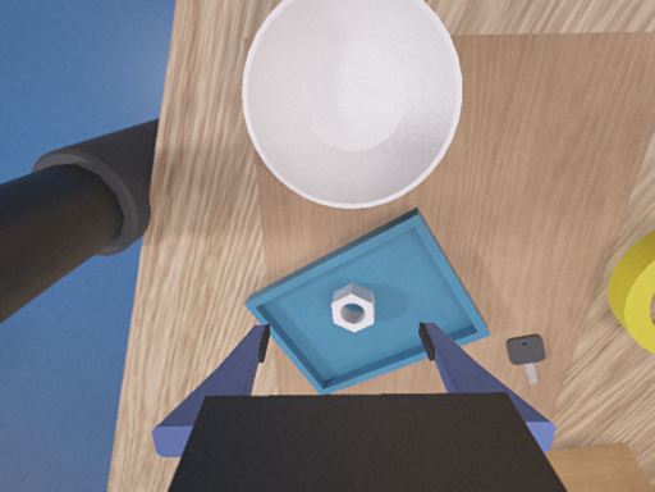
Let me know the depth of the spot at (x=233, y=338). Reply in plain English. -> The distance between the lens and the spot at (x=233, y=338) is 37.1 centimeters.
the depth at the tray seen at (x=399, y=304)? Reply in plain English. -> The scene depth at the tray seen at (x=399, y=304) is 31.9 centimeters.
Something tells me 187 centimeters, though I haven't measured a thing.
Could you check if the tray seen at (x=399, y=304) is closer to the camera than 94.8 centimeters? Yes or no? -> Yes.
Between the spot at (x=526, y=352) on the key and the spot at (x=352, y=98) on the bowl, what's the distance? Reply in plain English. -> Going straight from the spot at (x=526, y=352) on the key to the spot at (x=352, y=98) on the bowl covers 24.6 centimeters.
